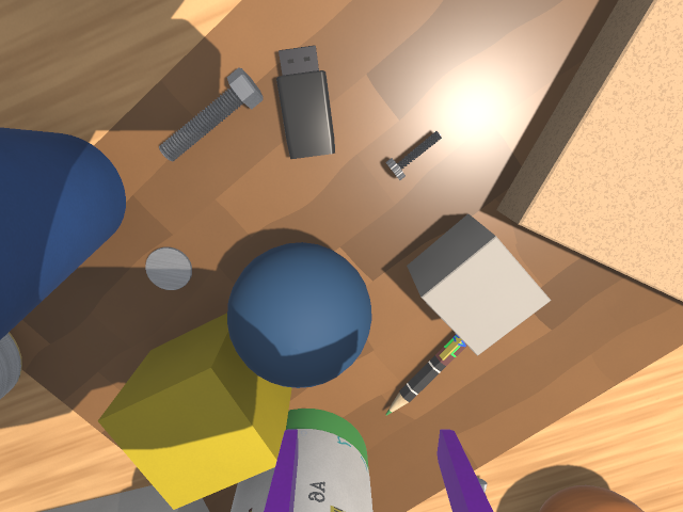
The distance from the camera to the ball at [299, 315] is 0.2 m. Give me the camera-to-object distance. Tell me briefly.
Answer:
The ball at [299, 315] has a depth from the camera of 0.2 m.
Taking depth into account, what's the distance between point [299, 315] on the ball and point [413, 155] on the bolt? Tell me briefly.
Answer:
From point [299, 315] on the ball to point [413, 155] on the bolt it is 0.11 m.
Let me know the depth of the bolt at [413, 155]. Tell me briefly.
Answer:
Seen from the camera, the bolt at [413, 155] lies at a depth of 0.242 m.
